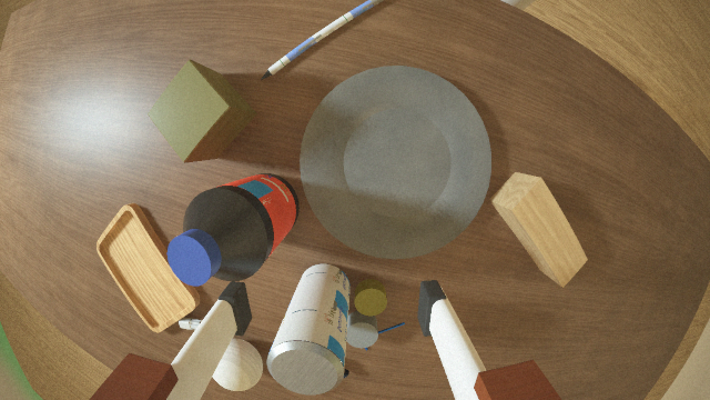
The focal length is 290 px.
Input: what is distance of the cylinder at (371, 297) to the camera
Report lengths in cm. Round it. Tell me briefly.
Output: Somewhere near 27 cm.
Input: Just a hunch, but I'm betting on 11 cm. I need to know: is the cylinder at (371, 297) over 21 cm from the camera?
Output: Yes.
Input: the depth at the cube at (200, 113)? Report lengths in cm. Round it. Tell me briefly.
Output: Around 20 cm.
